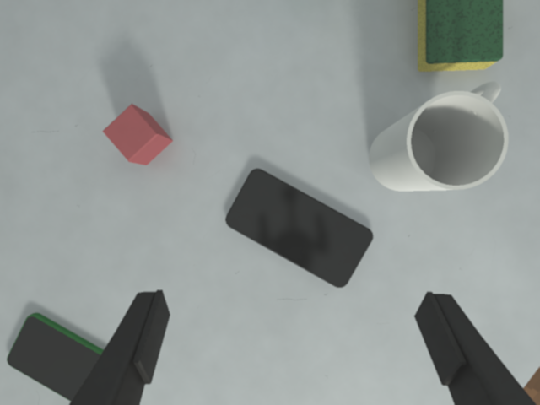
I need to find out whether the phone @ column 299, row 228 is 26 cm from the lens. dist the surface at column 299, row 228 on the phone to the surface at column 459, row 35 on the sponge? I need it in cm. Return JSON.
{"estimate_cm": 24.4}

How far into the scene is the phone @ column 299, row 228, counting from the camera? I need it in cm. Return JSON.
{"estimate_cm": 33.3}

